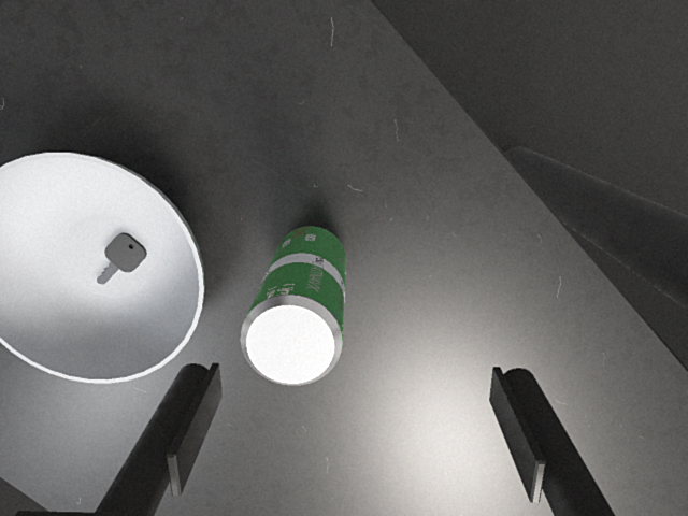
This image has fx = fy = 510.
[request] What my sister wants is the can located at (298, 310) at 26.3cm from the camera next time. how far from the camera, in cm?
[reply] 25.6
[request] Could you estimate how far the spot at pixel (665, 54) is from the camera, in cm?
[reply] 112.8
